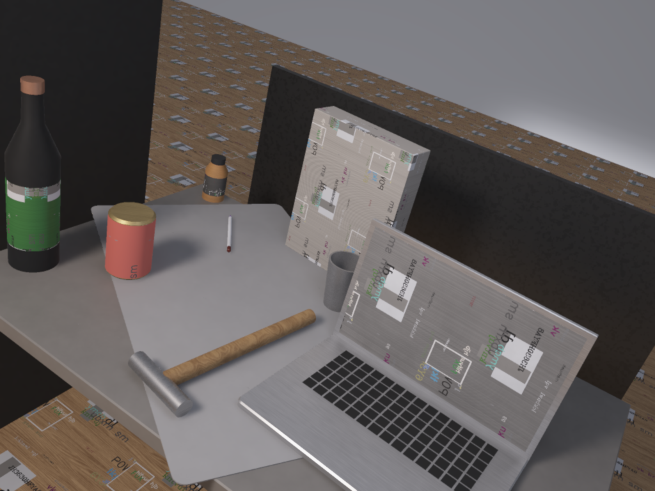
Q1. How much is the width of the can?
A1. About 7 cm across.

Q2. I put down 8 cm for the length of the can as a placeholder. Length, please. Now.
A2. Approximately 13 cm.

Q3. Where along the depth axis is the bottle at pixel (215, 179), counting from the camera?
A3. The bottle at pixel (215, 179) sits about 129 cm away.

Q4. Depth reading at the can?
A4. Approximately 96 cm.

